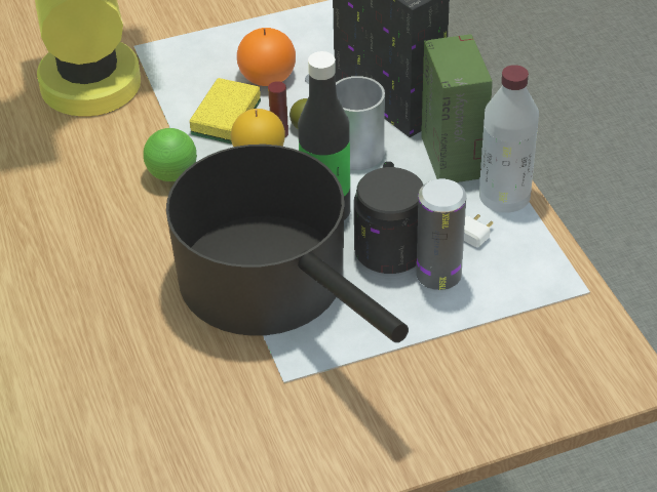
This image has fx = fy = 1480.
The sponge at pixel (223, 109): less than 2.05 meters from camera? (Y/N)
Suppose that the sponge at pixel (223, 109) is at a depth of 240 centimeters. N
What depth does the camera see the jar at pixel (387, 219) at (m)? 2.09
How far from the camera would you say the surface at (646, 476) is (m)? 3.24
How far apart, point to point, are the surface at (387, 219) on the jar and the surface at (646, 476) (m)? 1.41
